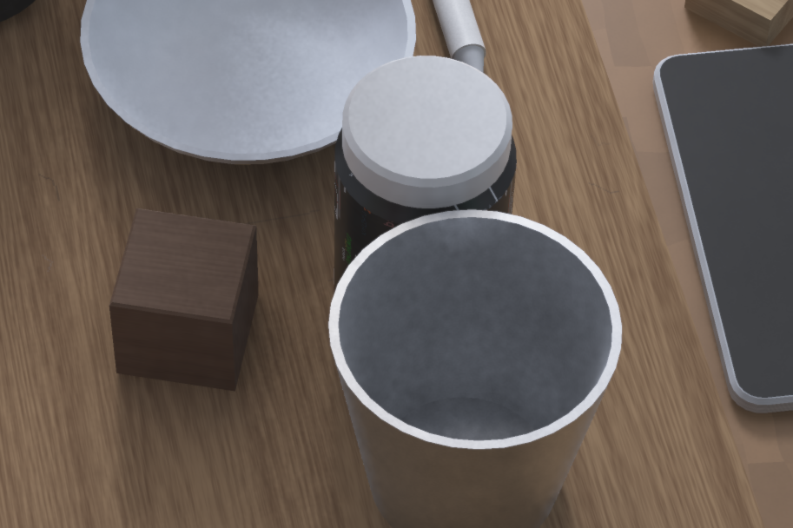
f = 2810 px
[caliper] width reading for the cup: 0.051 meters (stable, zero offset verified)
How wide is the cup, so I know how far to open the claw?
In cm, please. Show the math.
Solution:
True size = 5.1 cm (as stated)
So the width is 5.1 cm.
